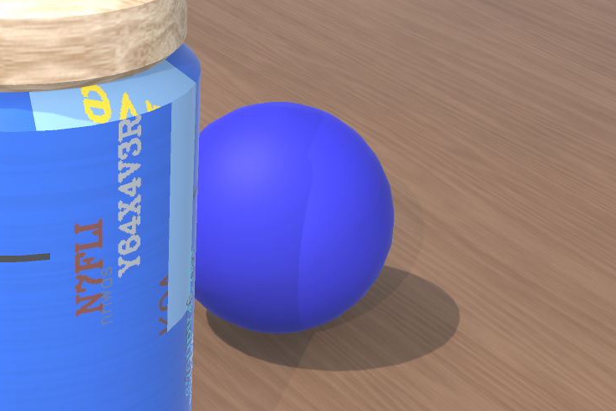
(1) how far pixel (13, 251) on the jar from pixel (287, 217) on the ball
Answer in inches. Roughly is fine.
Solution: 5 in
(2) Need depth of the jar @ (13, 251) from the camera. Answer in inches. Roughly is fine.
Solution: 9 in
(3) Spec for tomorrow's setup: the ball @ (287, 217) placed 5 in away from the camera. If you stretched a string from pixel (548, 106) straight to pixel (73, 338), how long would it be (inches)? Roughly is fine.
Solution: 15 in
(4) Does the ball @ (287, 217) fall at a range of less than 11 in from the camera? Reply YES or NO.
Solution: NO
